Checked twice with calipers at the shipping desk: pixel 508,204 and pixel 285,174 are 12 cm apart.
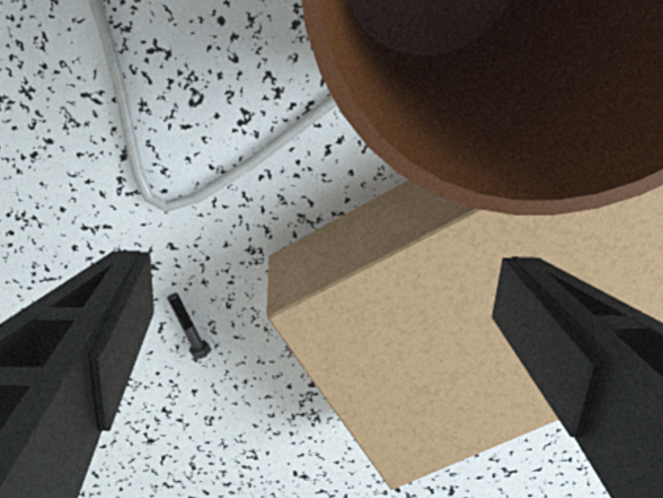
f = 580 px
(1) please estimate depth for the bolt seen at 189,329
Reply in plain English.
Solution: In camera coordinates, the bolt seen at 189,329 has a depth of 24.4 cm.
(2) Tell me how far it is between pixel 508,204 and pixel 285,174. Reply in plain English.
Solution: A string stretched from pixel 508,204 to pixel 285,174 would measure 12 cm.
